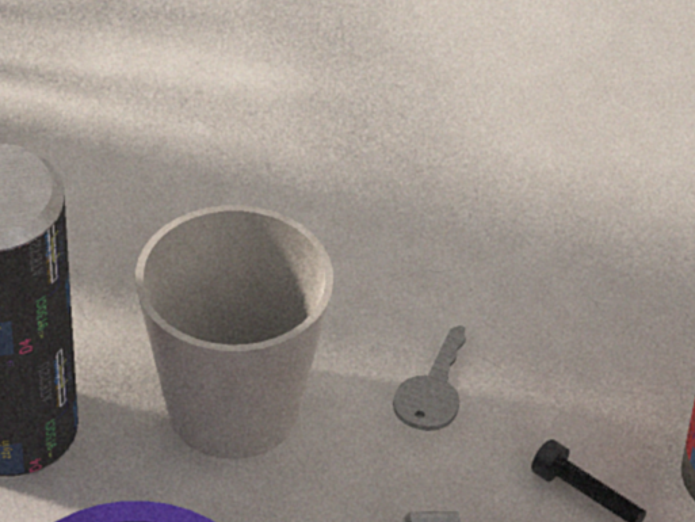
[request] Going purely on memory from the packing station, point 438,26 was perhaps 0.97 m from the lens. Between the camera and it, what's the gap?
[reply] 1.171 m
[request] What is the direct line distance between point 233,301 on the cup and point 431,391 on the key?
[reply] 0.086 m
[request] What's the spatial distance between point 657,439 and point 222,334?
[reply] 0.175 m
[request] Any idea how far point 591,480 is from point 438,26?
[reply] 0.272 m
